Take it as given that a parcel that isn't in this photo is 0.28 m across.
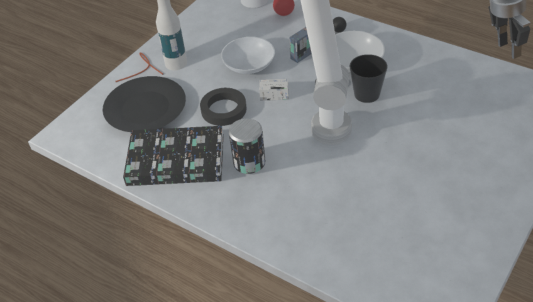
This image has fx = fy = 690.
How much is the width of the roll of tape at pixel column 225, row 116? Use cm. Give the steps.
Depth ≈ 169.3 cm
Endpoints: (200, 106), (246, 106)
Size in pixels = 246 - 200 = 46 px
Actual size = depth × size in pixels / focal length = 169.3 × 46 / 690 = 11.3 cm
